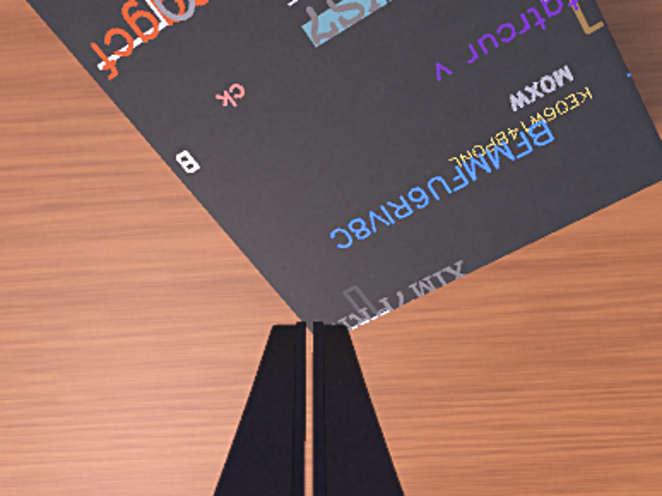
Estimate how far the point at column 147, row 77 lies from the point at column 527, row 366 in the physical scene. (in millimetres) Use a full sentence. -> A string stretched from the point at column 527, row 366 to the point at column 147, row 77 would measure 206 mm.
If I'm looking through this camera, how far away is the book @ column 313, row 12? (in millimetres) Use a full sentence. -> The book @ column 313, row 12 has a depth from the camera of 219 mm.
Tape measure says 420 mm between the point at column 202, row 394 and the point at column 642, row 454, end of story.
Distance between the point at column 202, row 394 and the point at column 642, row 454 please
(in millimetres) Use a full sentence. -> A string stretched from the point at column 202, row 394 to the point at column 642, row 454 would measure 420 mm.
